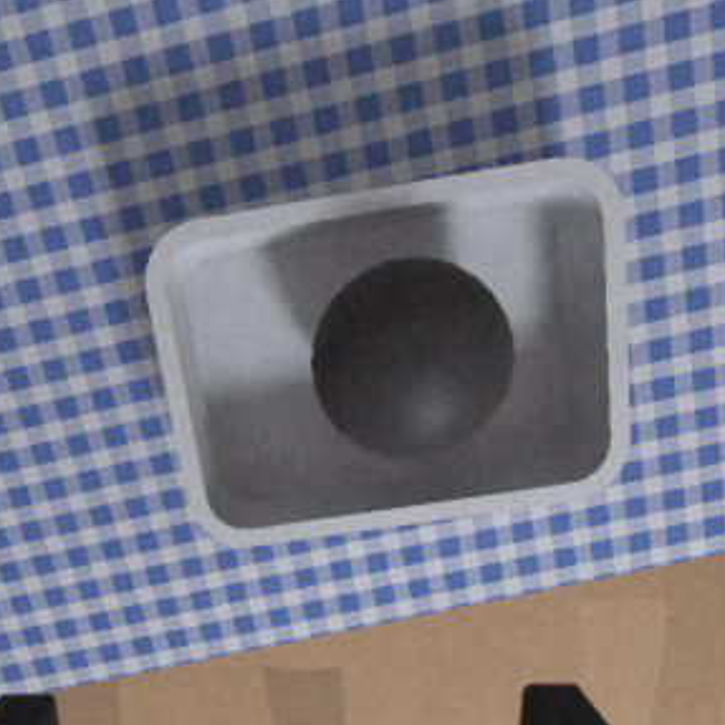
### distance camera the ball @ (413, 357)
~18.2 centimetres

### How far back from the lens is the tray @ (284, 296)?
~24.1 centimetres

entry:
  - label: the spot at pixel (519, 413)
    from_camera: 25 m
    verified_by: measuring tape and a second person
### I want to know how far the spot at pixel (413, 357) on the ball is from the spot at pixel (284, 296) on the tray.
~7.6 centimetres

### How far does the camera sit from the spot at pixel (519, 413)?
Roughly 25.2 centimetres. The 25 m figure must have the wrong number or unit.

